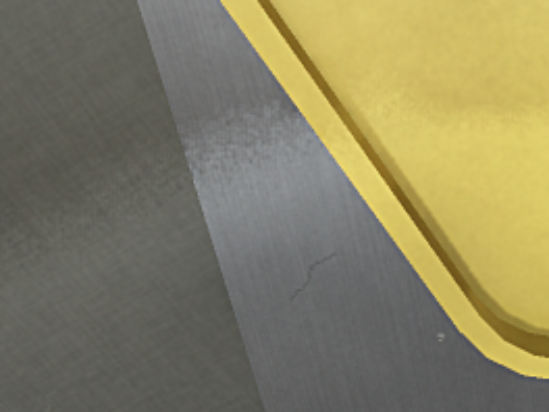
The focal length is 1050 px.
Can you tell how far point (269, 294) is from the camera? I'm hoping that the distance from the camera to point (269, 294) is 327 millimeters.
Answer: 269 millimeters
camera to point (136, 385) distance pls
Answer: 285 millimeters
